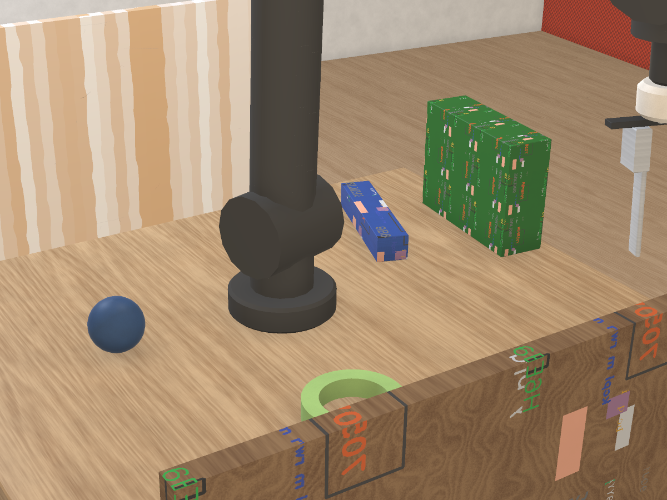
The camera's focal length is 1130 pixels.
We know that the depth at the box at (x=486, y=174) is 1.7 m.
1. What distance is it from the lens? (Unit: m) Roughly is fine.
1.7 m
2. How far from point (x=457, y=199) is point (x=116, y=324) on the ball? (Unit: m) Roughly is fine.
0.6 m
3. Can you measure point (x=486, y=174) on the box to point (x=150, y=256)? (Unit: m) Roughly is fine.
0.5 m
